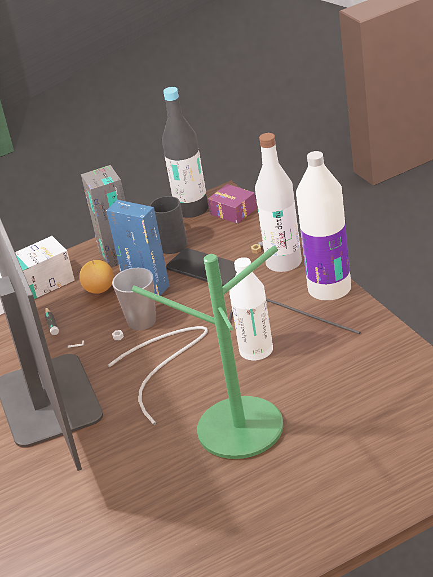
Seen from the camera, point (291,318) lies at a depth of 2.55m.
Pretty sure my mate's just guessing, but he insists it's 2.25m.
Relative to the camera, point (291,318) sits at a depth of 2.55m.
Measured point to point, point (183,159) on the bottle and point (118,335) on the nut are 0.46m apart.
